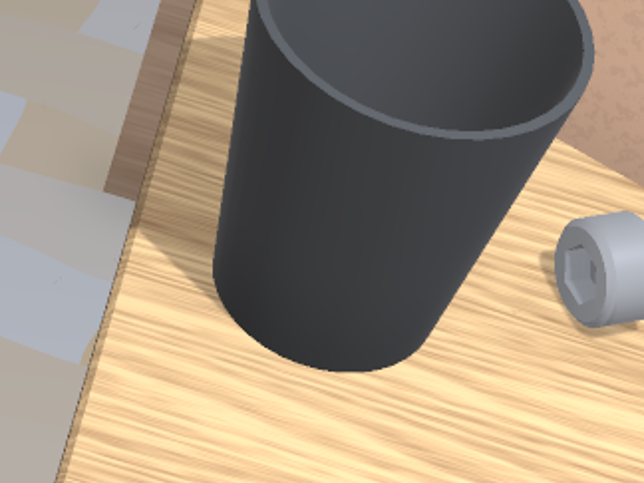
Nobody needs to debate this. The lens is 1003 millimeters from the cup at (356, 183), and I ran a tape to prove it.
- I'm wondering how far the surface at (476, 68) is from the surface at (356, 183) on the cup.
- 83 millimeters
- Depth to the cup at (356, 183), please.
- 1003 millimeters
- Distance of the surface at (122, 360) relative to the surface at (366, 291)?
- 72 millimeters
